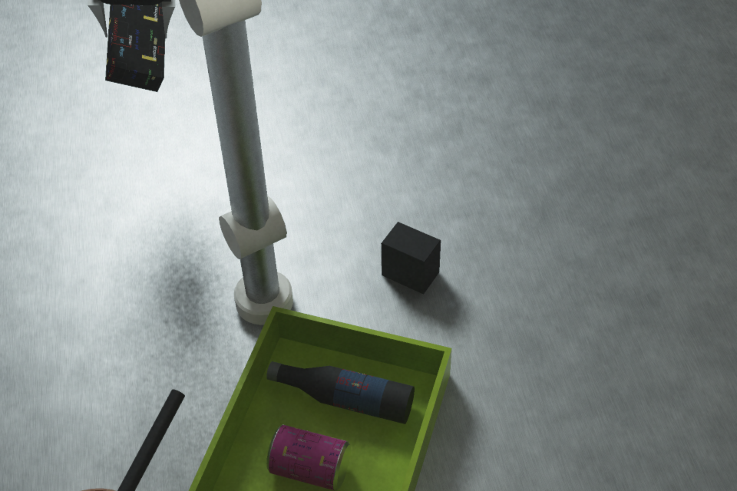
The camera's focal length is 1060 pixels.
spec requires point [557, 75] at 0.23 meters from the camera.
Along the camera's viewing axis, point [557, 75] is 2.2 meters out.
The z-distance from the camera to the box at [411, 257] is 1.78 meters.
